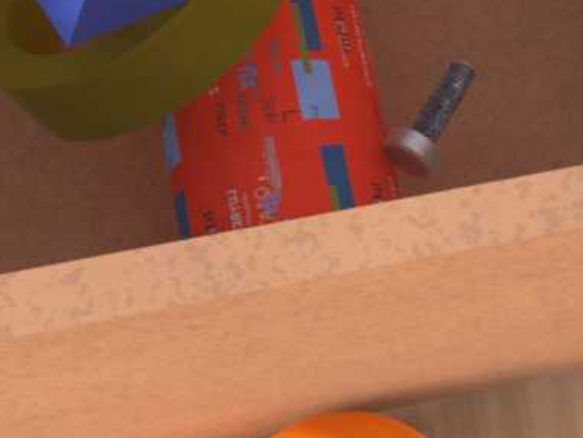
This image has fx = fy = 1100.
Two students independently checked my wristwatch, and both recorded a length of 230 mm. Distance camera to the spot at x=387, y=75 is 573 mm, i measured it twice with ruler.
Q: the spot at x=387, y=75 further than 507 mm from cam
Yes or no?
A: yes
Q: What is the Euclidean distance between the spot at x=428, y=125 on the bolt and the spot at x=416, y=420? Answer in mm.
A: 147 mm
